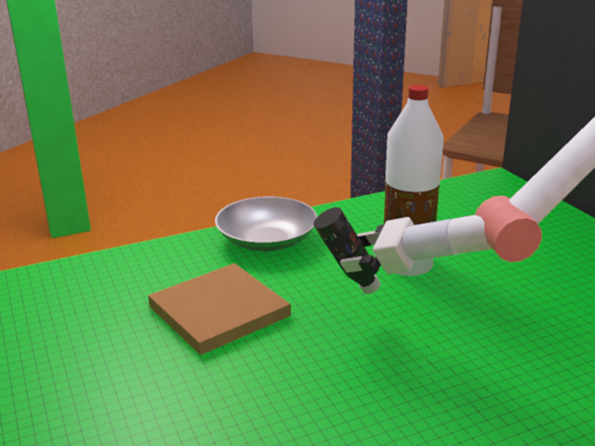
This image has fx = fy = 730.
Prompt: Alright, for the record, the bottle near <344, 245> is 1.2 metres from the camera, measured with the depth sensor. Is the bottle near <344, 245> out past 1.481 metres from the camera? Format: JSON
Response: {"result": false}

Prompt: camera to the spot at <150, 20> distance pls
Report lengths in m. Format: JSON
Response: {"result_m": 4.944}

